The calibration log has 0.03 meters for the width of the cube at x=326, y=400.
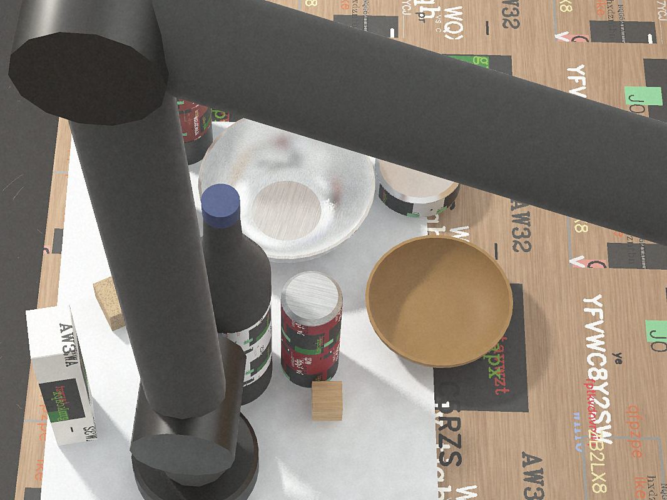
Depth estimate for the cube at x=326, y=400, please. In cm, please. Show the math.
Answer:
Physical size = 3.0 cm (as stated)
Edges: (311, 401), (342, 401)
Apparent size = 342 - 311 = 31 px
Focal length ~ 1630 px
Distance = focal length * physical size / apparent size = 1630 * 3.0 / 31 = 157.7 cm
